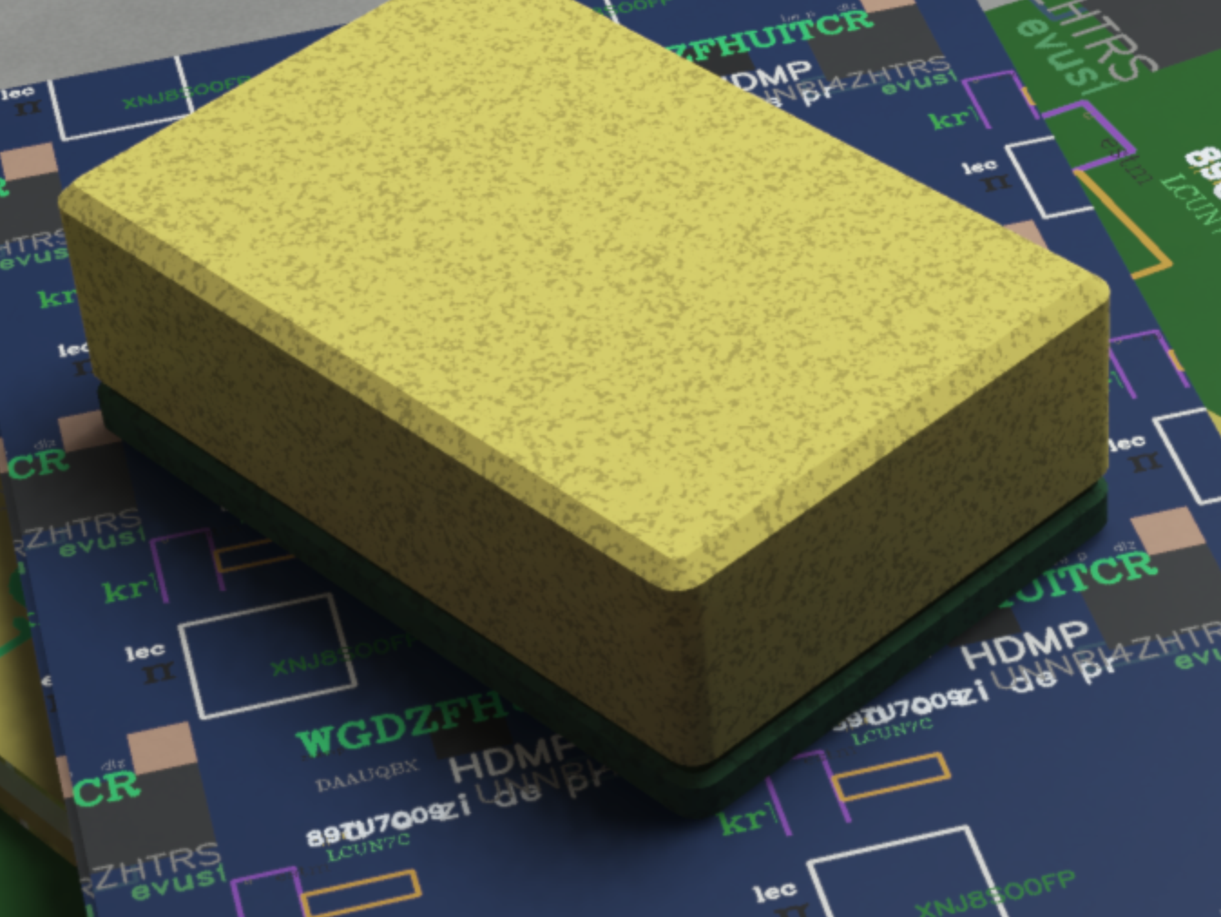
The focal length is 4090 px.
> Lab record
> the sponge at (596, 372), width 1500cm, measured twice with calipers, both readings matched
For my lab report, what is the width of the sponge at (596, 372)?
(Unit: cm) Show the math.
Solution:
1500cm can't be right, so I'll go by the picture.
Depth ≈ 41.2 cm
Endpoints: (401, 628), (759, 98)
Size in the image = √((759 - 401)² + (628 - 98)²) = 640 px
True size = depth · size in the image / focal length = 41.2 · 640 / 4090 = 6.4 cm
